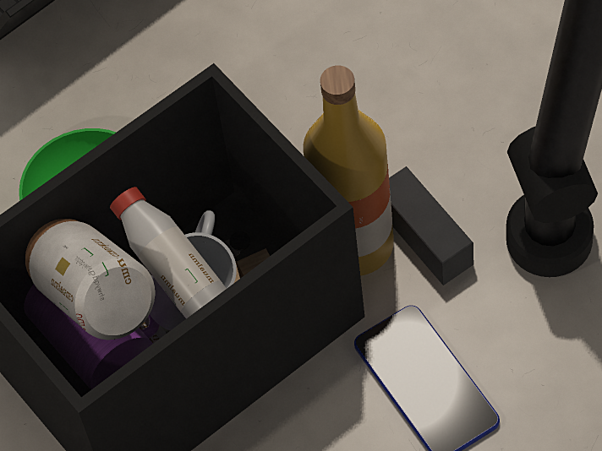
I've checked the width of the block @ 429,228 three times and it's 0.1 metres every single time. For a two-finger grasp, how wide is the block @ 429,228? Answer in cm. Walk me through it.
Real size ≈ 10.0 cm (given)
So the width is 10.0 cm.
